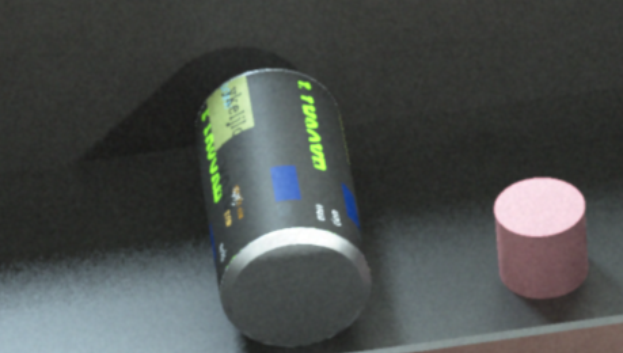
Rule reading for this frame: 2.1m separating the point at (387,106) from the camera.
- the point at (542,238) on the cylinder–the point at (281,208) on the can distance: 0.1m
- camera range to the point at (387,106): 2.1m
